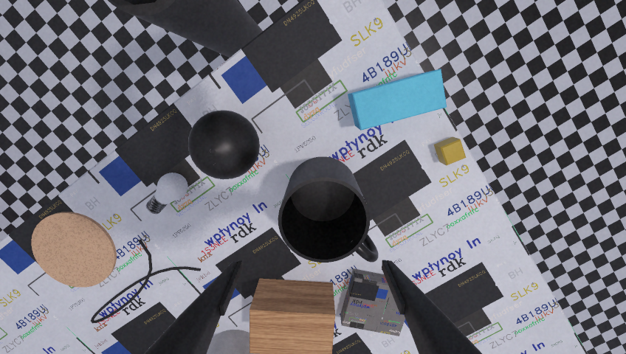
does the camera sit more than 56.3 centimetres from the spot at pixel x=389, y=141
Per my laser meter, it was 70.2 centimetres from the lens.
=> yes
